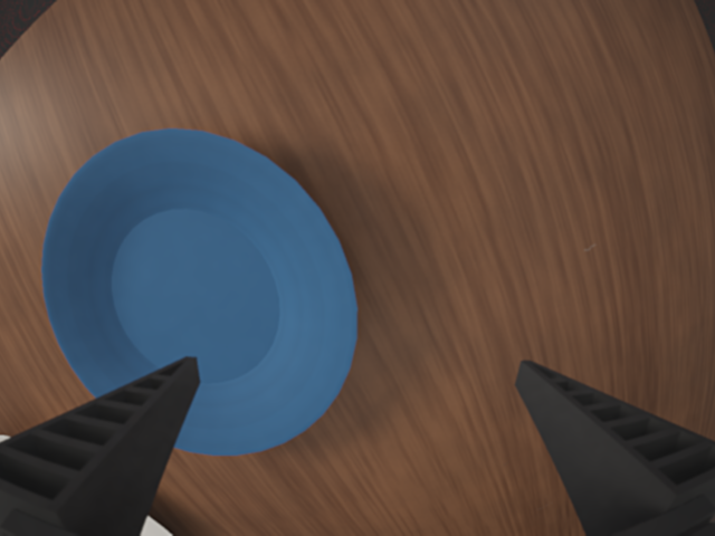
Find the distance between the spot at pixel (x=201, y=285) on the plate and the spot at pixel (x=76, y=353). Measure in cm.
Around 8.7 centimeters.
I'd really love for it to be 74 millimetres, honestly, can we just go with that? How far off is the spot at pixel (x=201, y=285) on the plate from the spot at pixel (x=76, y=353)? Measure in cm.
I'd say 8.7 centimeters.
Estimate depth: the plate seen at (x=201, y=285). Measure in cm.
Estimated at 17.1 centimeters.
